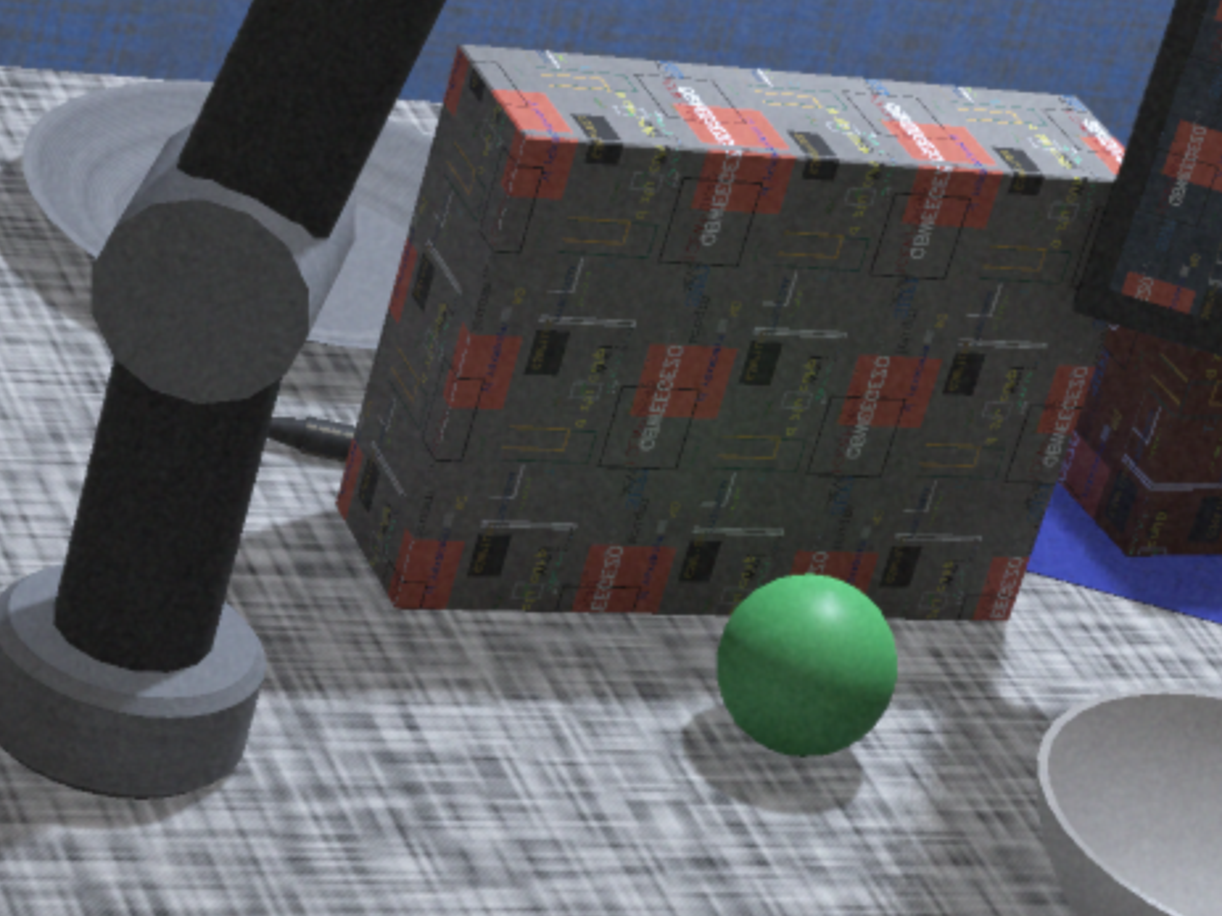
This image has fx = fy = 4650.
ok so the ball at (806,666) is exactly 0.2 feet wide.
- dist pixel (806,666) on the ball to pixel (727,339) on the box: 0.4 feet
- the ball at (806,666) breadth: 0.2 feet
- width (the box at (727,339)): 0.8 feet
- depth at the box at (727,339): 5.3 feet
